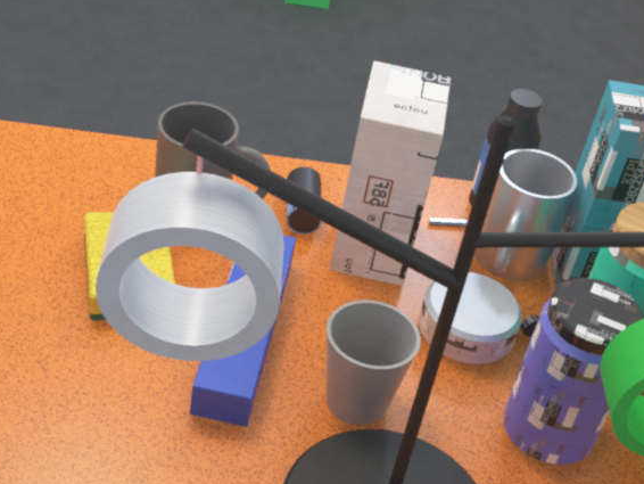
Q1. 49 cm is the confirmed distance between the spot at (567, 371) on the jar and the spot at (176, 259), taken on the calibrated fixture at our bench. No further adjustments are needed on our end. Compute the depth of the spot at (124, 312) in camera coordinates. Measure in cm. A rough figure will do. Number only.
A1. 88

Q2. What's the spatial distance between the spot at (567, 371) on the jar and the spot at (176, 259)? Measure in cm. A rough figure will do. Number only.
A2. 49

